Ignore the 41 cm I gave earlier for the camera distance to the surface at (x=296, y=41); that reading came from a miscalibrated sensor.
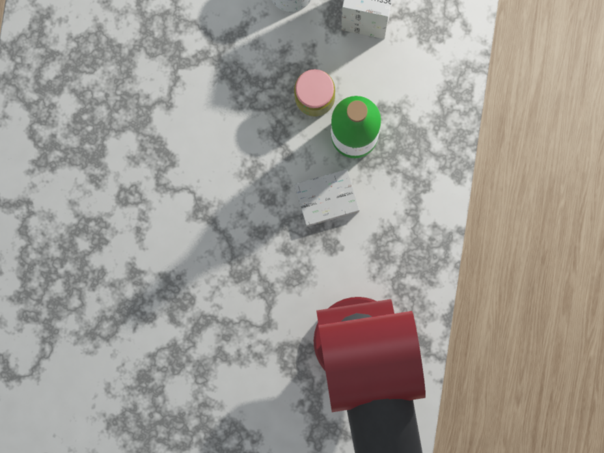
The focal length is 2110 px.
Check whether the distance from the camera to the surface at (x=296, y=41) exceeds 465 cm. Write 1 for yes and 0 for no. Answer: 0
